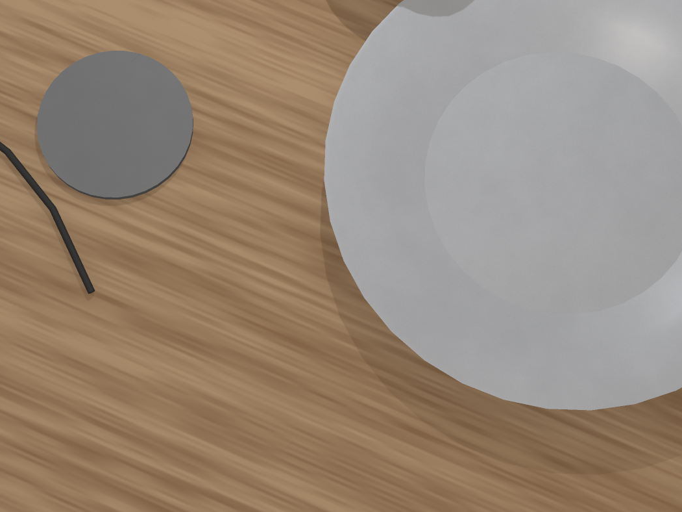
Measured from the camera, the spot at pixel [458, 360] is 82.7cm away.
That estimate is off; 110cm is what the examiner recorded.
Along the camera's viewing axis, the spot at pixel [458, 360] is 110cm out.
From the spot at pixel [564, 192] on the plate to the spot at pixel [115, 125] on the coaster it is 34cm.
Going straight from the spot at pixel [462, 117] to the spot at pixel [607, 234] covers 13.9cm.
